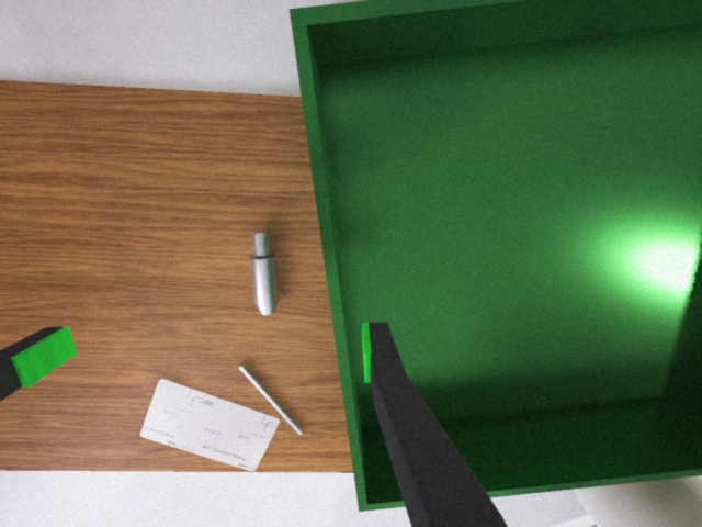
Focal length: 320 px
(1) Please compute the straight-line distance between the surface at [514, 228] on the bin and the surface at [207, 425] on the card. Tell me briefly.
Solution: I get 24.1 cm.
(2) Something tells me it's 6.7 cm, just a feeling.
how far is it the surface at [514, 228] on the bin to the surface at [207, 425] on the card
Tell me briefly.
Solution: Estimated: 24.1 cm.
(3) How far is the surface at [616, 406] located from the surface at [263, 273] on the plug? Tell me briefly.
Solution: Just about 26.1 cm.
